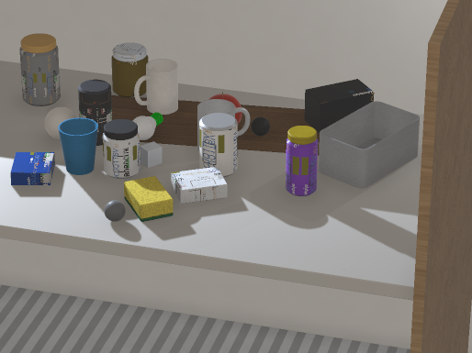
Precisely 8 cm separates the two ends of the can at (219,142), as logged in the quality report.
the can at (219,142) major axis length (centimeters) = 8
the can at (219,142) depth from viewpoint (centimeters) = 250
